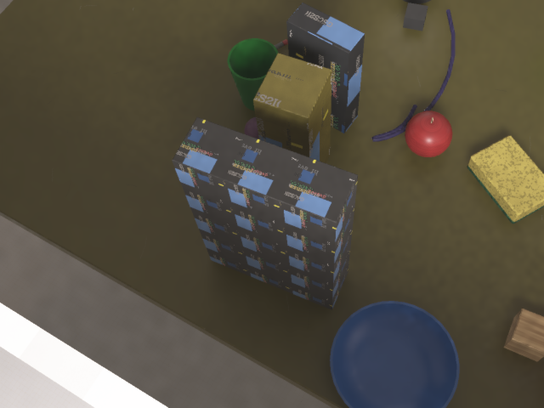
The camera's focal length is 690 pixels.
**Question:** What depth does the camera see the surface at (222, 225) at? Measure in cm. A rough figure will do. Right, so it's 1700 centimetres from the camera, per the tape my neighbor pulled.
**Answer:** Roughly 78 centimetres. The 1700 centimetres figure must have the wrong number or unit.

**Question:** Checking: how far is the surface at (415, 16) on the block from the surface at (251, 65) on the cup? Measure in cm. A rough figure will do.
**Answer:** That's roughly 26 centimetres.

